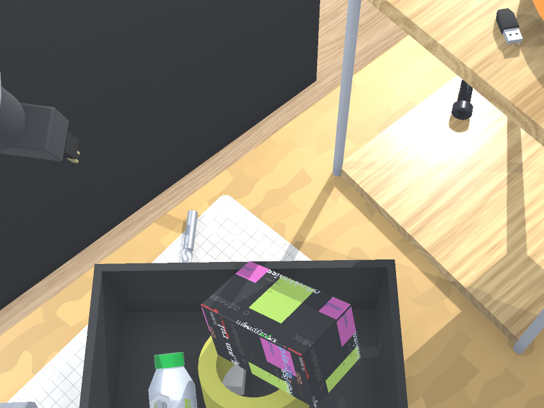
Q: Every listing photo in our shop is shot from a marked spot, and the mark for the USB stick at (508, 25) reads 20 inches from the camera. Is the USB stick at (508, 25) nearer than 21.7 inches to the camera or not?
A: yes
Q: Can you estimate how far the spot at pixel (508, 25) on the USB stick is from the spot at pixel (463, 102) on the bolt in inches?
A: 10.4 inches
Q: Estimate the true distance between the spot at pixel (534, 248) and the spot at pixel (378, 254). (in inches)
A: 5.6 inches
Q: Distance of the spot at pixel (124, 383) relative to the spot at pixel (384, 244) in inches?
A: 10.6 inches
